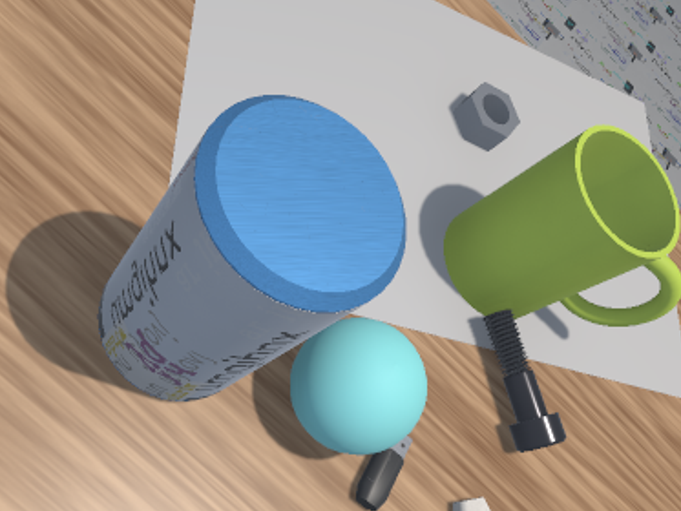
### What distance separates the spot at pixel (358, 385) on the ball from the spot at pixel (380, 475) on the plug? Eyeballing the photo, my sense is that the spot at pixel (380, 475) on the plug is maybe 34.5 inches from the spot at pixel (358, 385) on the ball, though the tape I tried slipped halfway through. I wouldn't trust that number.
Around 2.4 inches

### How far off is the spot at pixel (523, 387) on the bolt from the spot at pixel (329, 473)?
Around 4.4 inches

